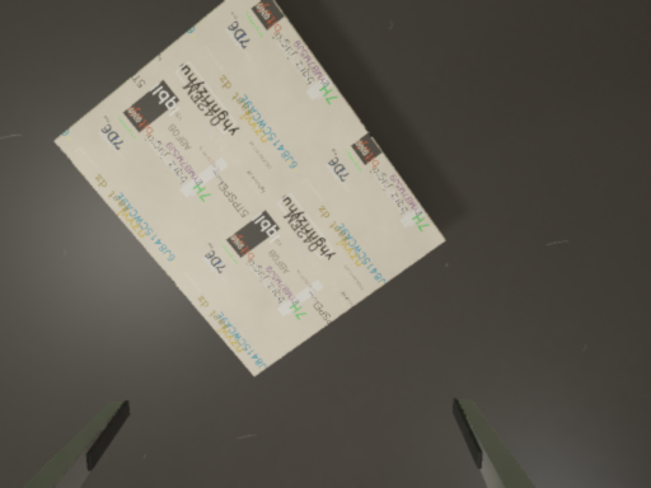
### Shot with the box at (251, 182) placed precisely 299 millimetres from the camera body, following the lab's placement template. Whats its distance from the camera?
299 millimetres

